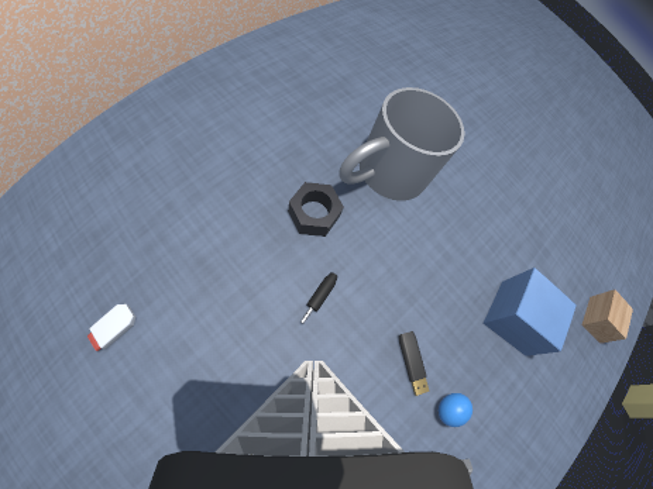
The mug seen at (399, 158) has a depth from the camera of 0.267 m.
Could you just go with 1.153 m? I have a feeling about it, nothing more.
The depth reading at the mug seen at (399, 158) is 0.267 m.
